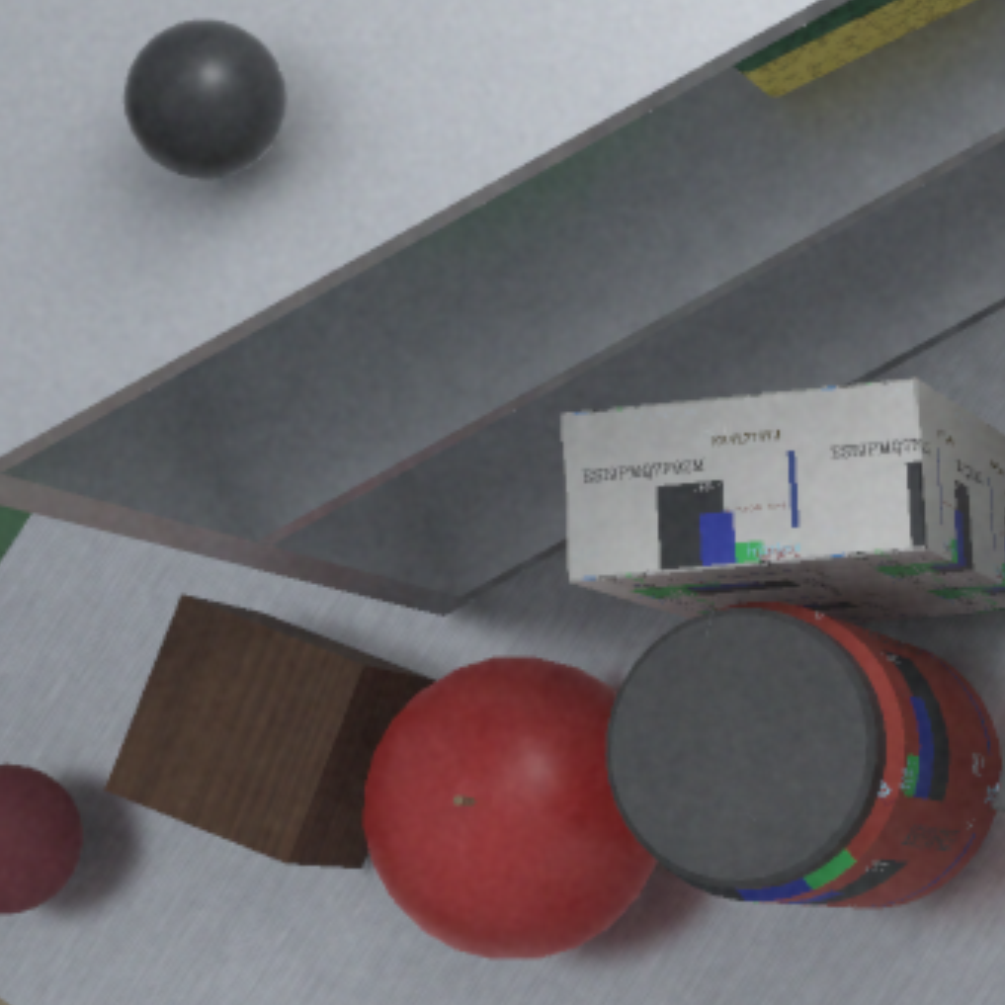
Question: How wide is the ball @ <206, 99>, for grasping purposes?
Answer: ~0.032m

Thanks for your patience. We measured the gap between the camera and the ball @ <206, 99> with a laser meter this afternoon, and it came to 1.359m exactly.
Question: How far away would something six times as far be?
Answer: 8.154m

